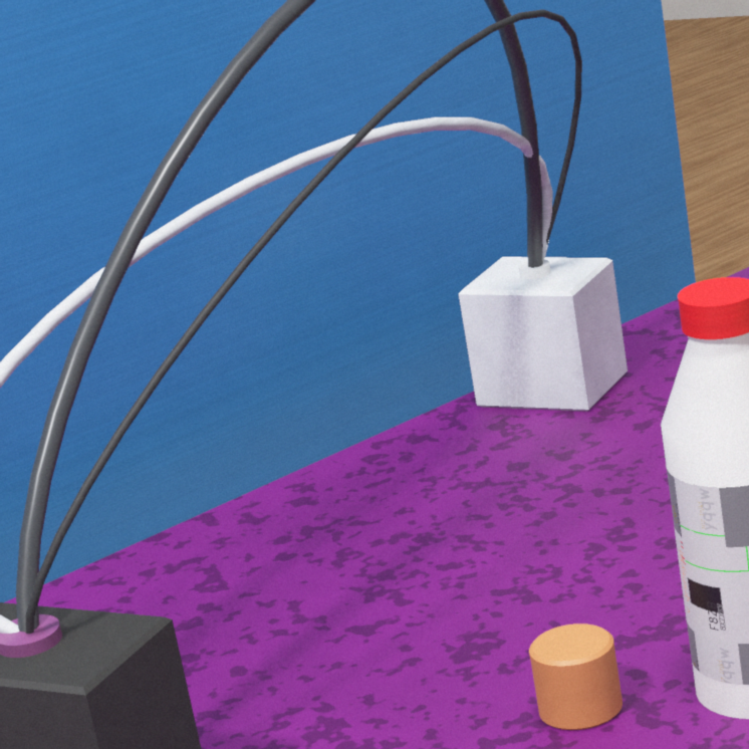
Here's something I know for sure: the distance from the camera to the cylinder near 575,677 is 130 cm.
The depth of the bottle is 125 cm.
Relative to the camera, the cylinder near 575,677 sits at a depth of 130 cm.
